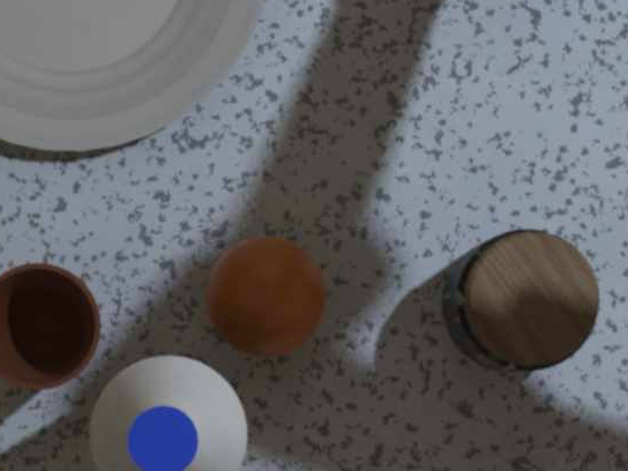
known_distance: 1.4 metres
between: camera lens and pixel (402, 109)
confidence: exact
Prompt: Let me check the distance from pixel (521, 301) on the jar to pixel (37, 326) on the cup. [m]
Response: About 0.328 metres.

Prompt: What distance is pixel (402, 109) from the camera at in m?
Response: 1.4 metres.

